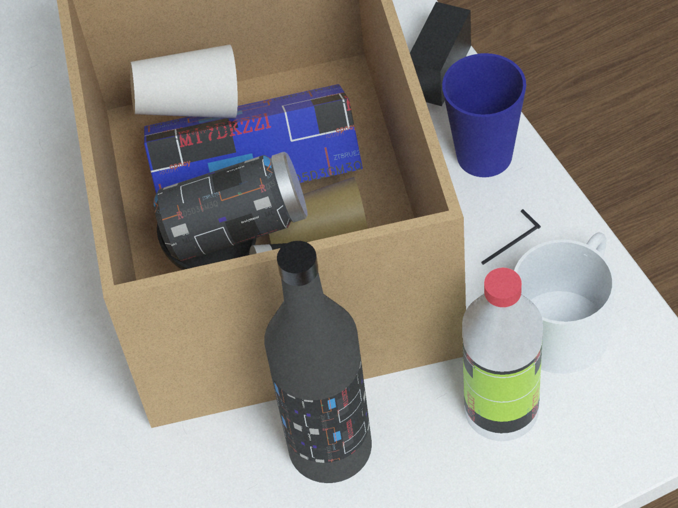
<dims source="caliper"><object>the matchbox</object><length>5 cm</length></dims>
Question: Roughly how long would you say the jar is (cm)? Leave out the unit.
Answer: 13

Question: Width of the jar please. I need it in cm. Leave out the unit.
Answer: 7

